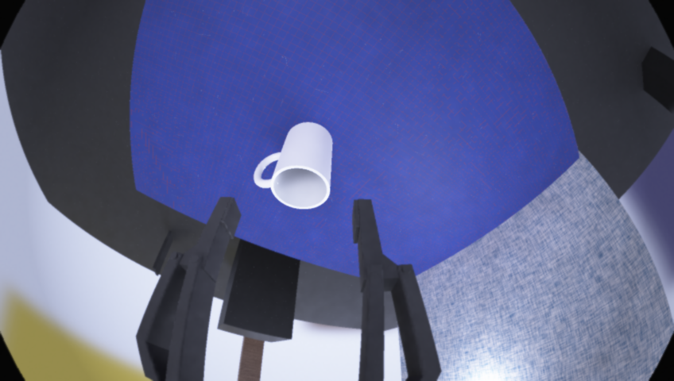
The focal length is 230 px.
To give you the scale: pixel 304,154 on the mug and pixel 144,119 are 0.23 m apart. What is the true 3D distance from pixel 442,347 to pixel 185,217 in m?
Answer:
~1.635 meters
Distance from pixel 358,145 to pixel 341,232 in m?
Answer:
~0.164 meters
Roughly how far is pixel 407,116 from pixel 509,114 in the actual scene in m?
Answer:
~0.129 meters
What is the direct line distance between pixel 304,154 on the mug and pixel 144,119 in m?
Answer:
0.23 meters
